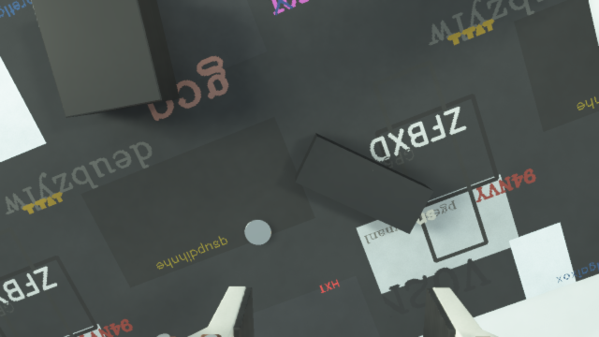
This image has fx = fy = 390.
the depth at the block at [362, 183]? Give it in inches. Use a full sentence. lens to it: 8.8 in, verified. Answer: The range from the camera to the block at [362, 183] is 8.8 in.
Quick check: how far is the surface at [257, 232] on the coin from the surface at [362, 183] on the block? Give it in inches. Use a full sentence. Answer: As the crow flies, the surface at [257, 232] on the coin to the surface at [362, 183] on the block is 2.8 in.
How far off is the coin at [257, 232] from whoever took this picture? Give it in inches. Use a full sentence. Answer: The camera is separated from the coin at [257, 232] by 9.6 in.
